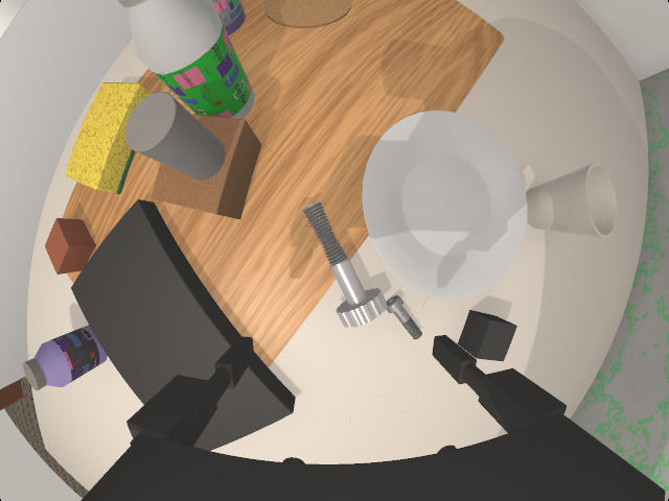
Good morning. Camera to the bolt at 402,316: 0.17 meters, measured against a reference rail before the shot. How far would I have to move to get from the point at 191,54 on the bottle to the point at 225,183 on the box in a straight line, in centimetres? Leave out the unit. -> 7.2
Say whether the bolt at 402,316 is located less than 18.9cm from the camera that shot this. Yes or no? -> Yes.
